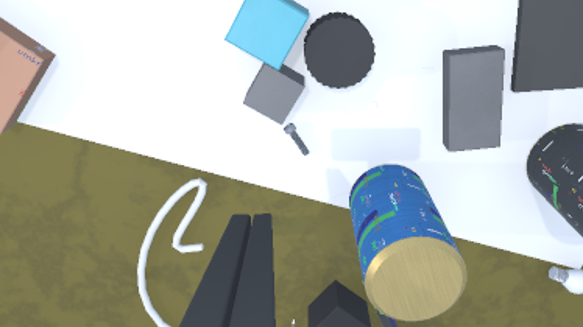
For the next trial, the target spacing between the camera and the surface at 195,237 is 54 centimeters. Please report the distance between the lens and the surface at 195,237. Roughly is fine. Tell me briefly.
The camera is 45 centimeters from the surface at 195,237.
